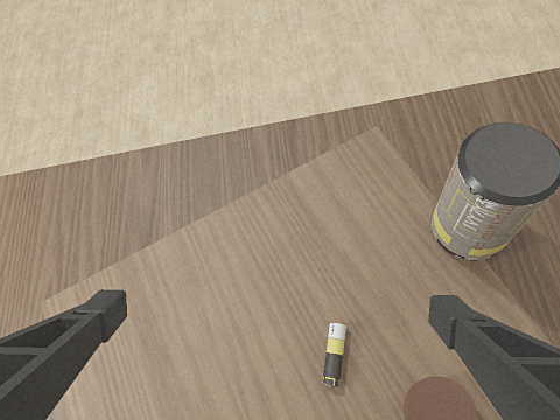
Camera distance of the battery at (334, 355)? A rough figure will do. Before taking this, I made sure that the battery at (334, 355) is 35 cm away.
Measured from the camera, the battery at (334, 355) is 35 cm away.

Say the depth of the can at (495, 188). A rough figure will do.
Measured from the camera, the can at (495, 188) is 28 cm away.

